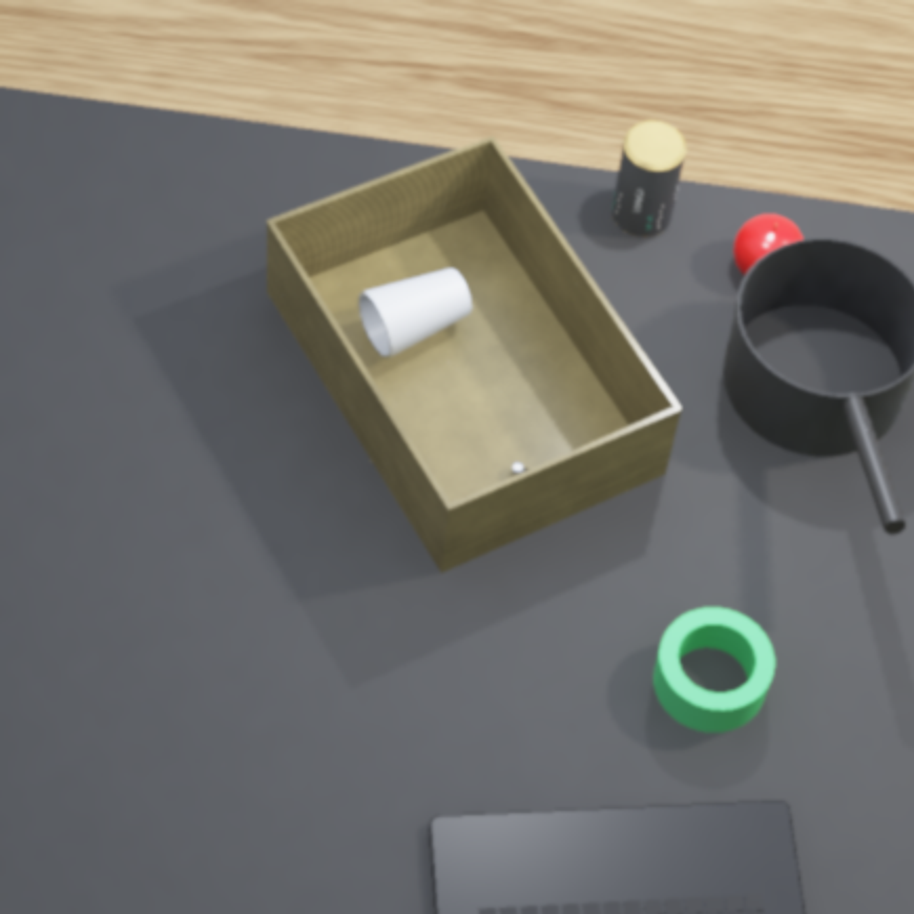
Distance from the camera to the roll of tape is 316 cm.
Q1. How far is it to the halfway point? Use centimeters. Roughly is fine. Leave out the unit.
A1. 158

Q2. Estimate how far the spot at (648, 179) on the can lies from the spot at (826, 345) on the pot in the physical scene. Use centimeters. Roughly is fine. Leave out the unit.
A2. 32

